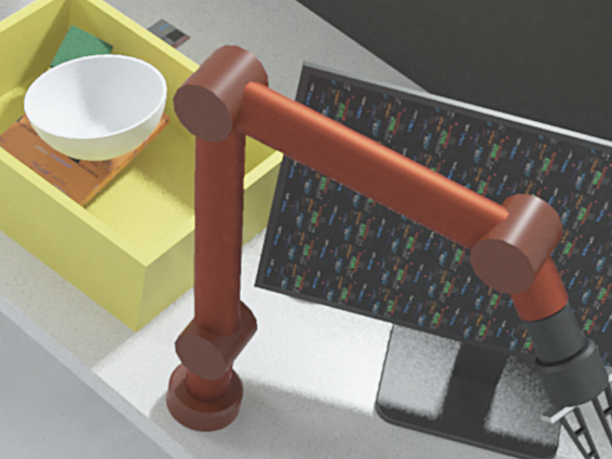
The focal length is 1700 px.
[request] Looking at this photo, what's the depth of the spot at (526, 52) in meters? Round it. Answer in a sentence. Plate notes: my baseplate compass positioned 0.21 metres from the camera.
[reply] It's 2.2 metres away.
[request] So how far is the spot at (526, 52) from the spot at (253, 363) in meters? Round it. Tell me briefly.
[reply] Around 0.6 metres.
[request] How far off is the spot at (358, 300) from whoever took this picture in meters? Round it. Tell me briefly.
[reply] Approximately 2 metres.
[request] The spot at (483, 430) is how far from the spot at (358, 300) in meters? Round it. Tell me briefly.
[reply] Looks like 0.2 metres.
